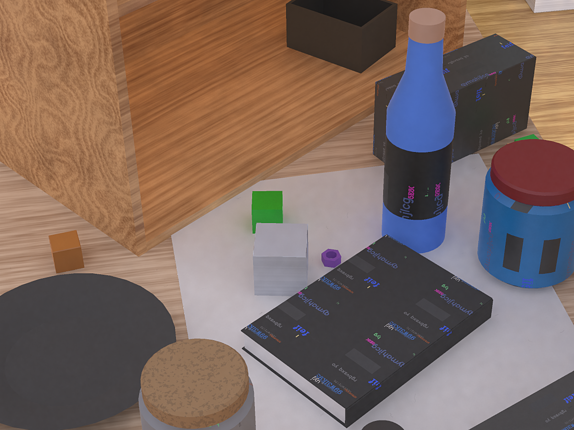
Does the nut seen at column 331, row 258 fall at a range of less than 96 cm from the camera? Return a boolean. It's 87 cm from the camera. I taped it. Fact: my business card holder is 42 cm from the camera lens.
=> true
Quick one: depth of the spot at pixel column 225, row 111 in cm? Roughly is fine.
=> 102
